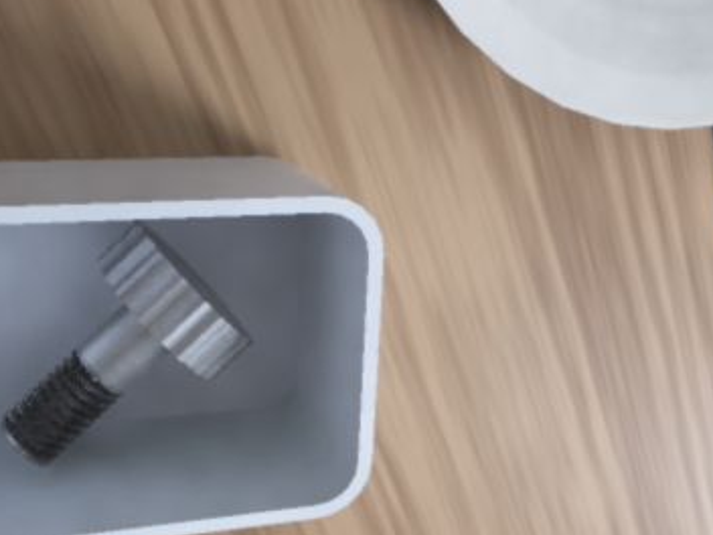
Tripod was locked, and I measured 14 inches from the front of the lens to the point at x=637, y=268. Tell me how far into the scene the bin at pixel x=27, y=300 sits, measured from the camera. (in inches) 11 inches
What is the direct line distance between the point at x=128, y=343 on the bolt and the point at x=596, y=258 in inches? 8 inches
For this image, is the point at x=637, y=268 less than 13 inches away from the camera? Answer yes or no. No
